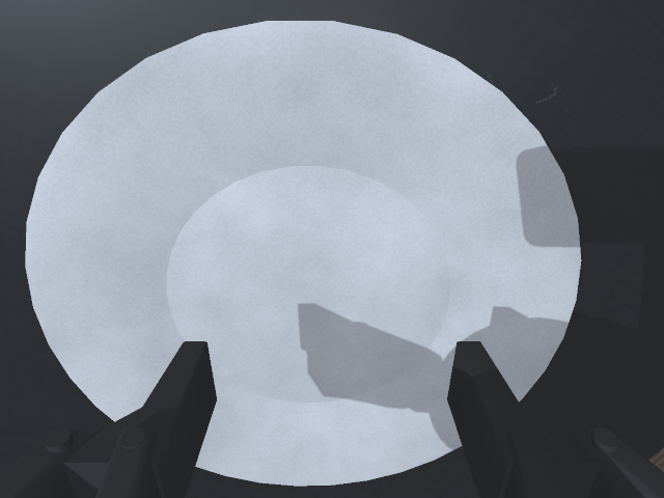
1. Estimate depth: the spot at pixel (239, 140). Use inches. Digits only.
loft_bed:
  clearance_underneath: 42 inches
4.9
